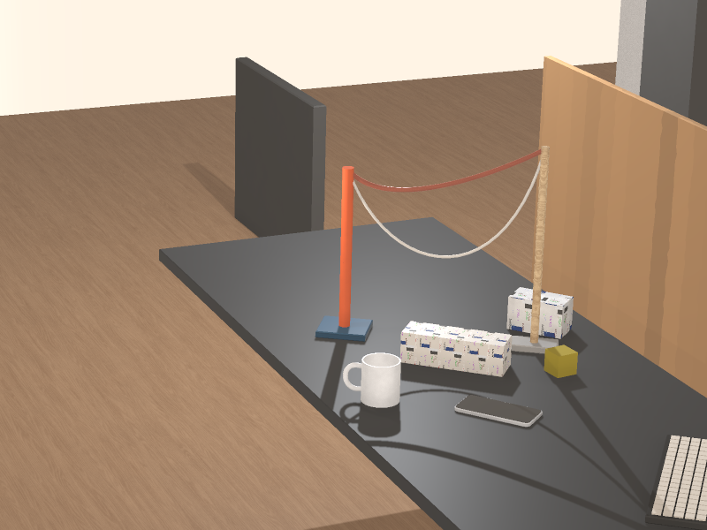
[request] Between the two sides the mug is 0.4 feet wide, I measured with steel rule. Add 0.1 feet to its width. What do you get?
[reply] That comes to 0.5 feet.
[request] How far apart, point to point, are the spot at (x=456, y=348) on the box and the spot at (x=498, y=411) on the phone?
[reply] It comes to 0.8 feet.
